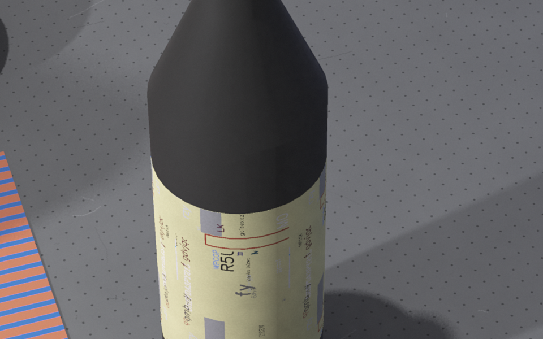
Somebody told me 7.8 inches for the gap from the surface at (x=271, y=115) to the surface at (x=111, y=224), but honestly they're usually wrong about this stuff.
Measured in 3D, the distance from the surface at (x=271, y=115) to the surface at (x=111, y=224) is 9.9 inches.
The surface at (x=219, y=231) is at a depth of 34.3 inches.
